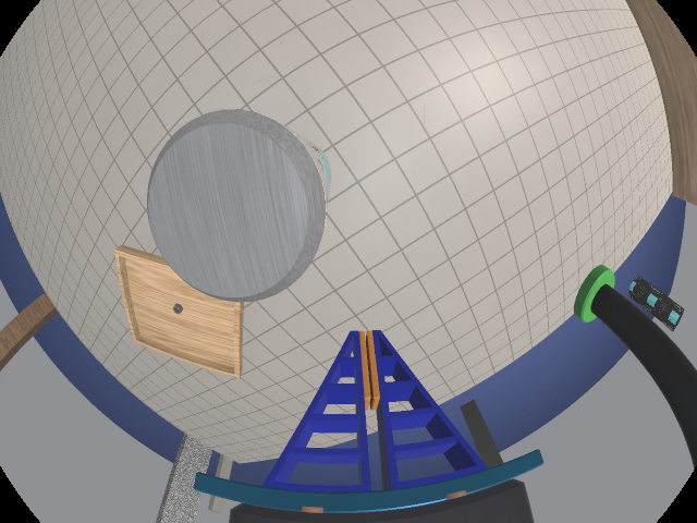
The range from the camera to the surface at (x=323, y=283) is 215 mm.
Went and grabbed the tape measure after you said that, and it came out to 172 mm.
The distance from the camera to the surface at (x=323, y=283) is 172 mm.
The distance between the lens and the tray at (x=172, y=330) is 181 mm.
